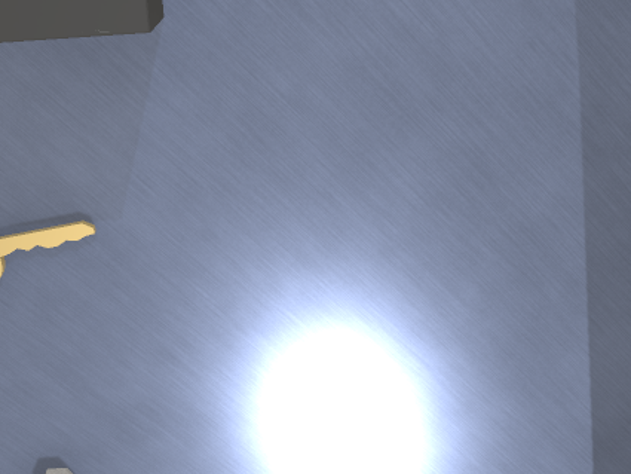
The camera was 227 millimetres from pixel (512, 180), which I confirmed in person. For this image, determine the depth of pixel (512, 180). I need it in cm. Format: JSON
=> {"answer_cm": 22.7}
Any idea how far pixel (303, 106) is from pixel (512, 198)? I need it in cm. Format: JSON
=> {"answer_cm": 7.1}
